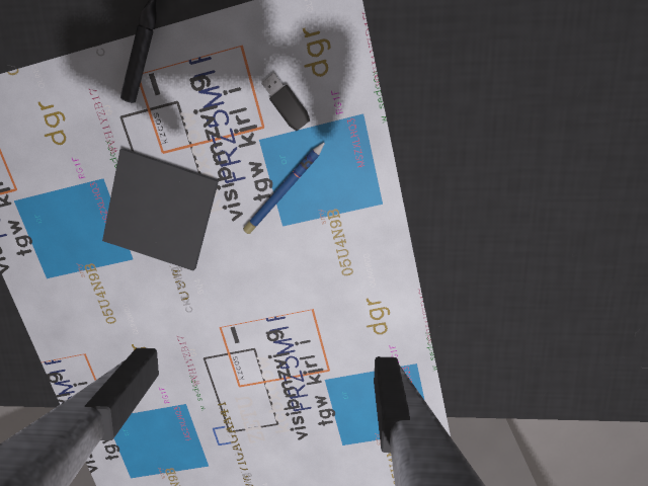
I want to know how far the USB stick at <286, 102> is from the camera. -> 13.5 inches.
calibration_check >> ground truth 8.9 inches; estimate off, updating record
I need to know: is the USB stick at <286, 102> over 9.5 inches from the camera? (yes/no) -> No.
